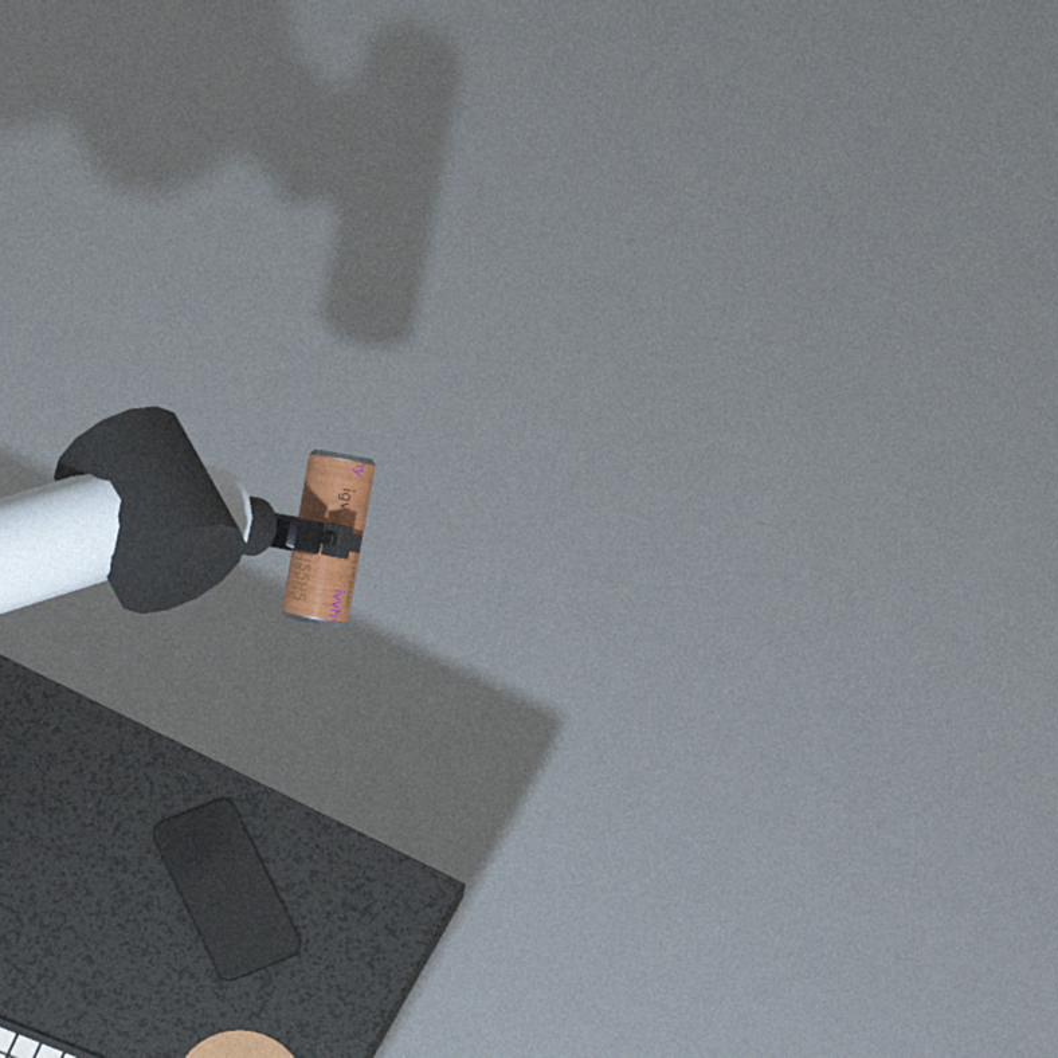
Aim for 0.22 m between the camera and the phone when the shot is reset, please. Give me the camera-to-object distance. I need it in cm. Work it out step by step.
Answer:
Real size ≈ 13.9 cm
Opposite edges: (189, 812), (263, 967)
Size in pixels = √((263 − 189)² + (967 − 812)²) = 172 px
Focal length ≈ 3390 px
Depth = focal length × real size ÷ size in pixels = 3390 × 13.9 ÷ 172 = 274.0 cm
